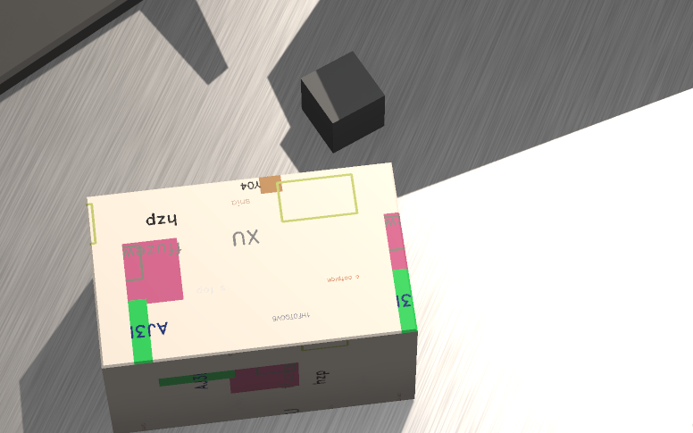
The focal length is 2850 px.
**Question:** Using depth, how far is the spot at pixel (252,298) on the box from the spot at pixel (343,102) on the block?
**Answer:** Somewhere around 12.2 centimeters.

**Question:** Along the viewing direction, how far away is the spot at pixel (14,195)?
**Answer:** Looks like 120 centimeters.

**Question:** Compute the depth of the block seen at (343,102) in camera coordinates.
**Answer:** Roughly 119.2 centimeters.

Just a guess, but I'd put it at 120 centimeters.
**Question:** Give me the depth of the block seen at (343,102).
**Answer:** Its depth is about 119.2 centimeters.

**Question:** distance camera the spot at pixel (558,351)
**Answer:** Roughly 116.6 centimeters from the viewpoint.

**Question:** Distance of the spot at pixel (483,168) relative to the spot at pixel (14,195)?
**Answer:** Somewhere around 19.8 centimeters.

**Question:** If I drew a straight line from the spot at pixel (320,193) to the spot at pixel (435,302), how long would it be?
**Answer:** ~8.1 centimeters

